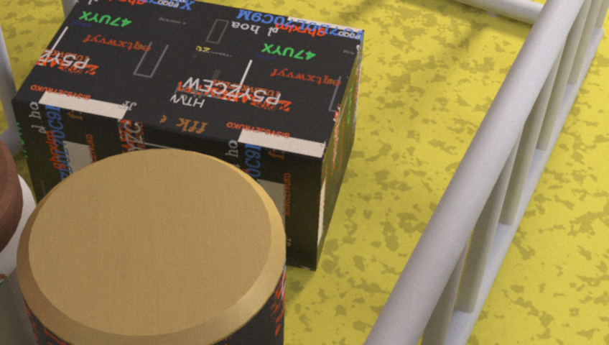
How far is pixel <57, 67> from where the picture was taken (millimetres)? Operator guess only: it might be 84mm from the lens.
380mm

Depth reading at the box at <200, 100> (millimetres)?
370mm

